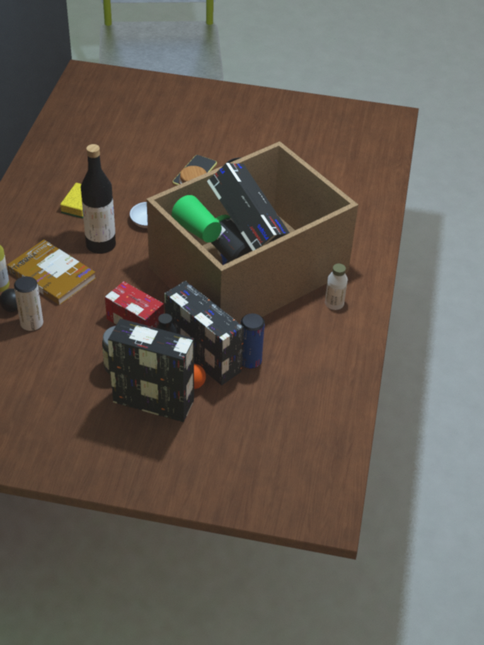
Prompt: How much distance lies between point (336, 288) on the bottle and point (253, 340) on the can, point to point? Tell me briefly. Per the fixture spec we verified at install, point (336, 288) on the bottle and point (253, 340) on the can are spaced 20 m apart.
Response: It looks closer to 0.28 m, so I'd double-check that 20 m.

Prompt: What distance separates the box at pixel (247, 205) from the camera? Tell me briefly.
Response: About 2.41 m.

